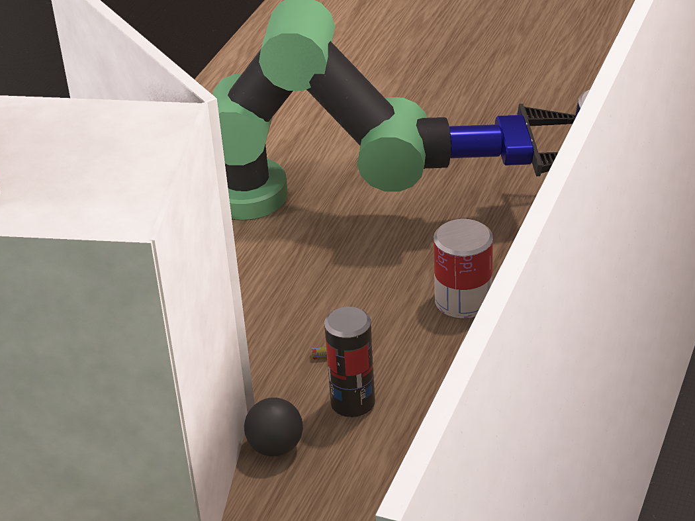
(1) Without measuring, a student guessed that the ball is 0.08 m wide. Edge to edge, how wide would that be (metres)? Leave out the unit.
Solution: 0.07
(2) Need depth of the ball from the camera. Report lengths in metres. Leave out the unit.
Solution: 1.71
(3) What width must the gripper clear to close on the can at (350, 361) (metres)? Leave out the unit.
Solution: 0.05
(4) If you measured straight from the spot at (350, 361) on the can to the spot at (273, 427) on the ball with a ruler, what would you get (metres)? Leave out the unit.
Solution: 0.11
